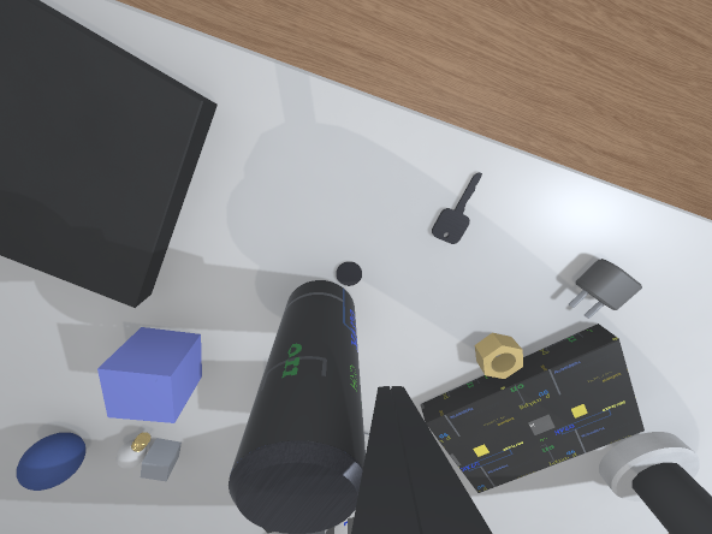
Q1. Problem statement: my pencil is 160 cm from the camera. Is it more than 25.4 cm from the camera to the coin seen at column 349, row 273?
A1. no

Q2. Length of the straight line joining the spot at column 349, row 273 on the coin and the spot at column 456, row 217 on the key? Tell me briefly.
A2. Estimated: 8.6 cm.

